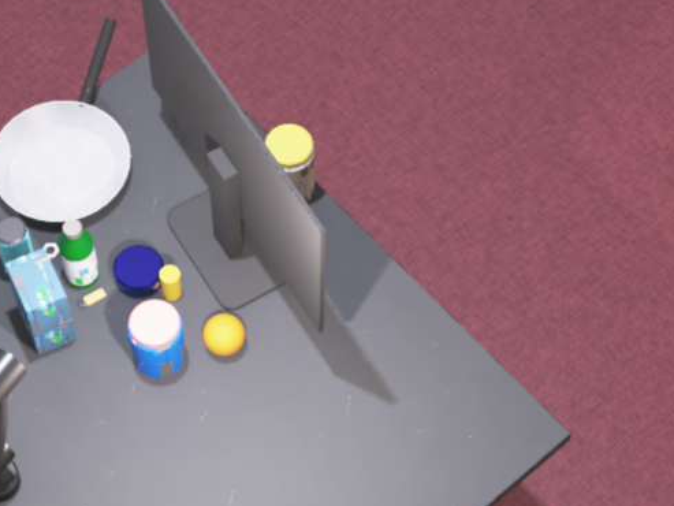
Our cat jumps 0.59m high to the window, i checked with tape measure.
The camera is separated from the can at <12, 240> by 3.13m.
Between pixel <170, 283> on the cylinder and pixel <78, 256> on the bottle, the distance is 0.16m.
